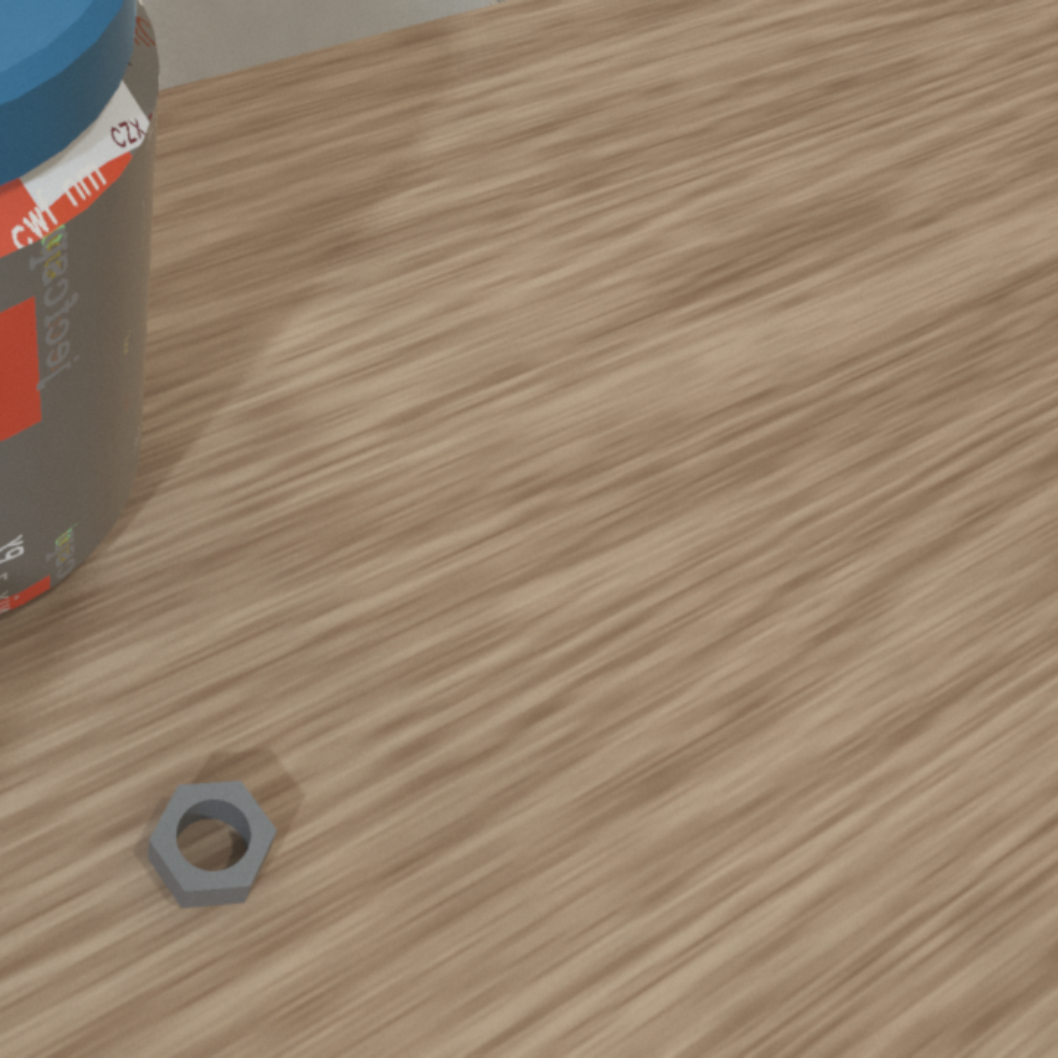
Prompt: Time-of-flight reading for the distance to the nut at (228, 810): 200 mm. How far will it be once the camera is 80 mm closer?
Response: That would be 120 mm.

